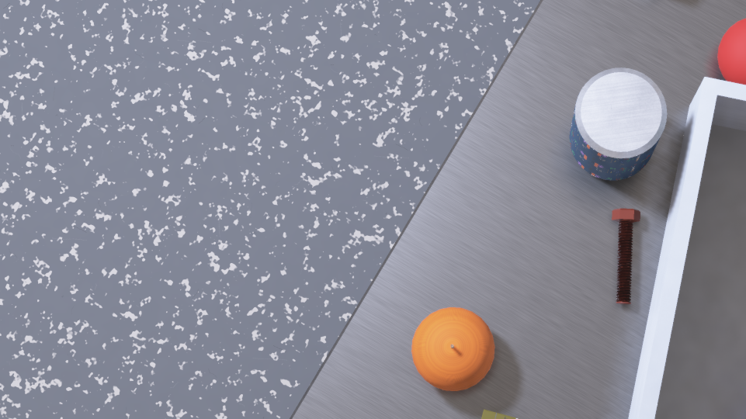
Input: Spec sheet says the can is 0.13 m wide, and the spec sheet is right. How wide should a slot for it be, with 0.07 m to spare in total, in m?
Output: 0.2
